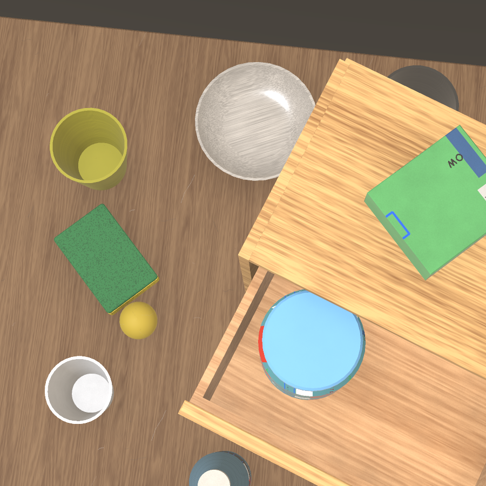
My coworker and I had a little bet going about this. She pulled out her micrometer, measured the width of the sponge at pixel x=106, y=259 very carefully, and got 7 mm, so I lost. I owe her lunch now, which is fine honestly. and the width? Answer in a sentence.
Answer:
About 7 cm, going by the photo. Is 7 mm a typo?
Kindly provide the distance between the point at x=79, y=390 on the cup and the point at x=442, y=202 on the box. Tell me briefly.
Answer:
Around 58 cm.
